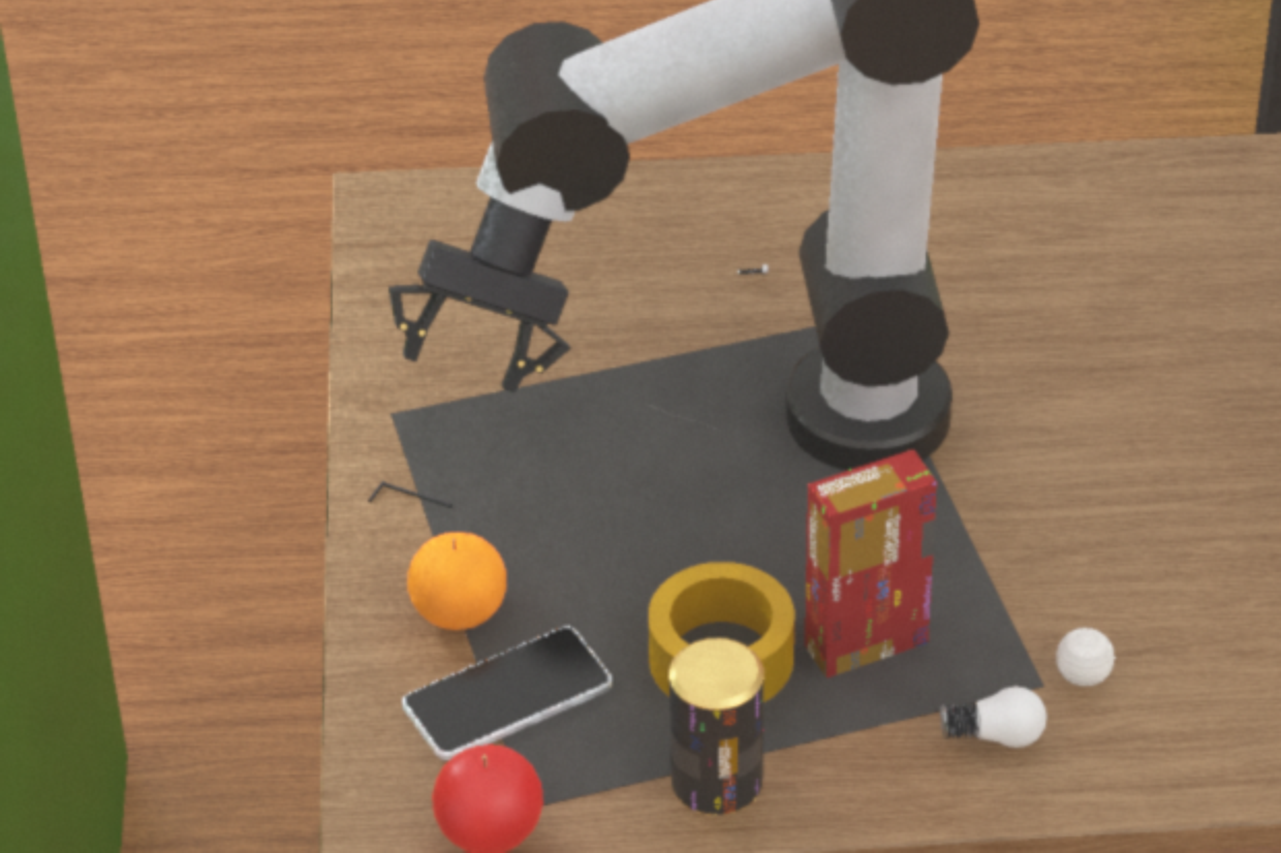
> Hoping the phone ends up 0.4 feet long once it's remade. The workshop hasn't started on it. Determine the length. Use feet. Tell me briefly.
0.5 feet.
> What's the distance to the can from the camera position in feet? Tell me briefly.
8.1 feet or so.
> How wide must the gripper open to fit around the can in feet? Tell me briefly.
I'd put it at 0.2 feet.
